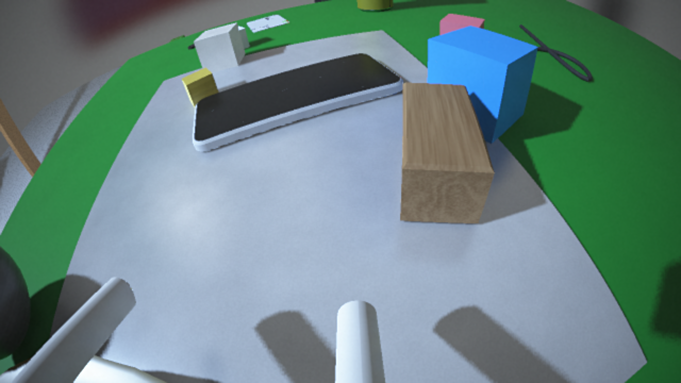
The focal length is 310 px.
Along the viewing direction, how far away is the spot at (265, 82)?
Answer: 0.221 meters.
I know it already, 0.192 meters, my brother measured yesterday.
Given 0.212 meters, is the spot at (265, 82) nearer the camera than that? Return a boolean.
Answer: True
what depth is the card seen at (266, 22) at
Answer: 0.361 meters.
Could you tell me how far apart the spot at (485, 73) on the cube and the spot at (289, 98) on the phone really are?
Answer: 0.106 meters.
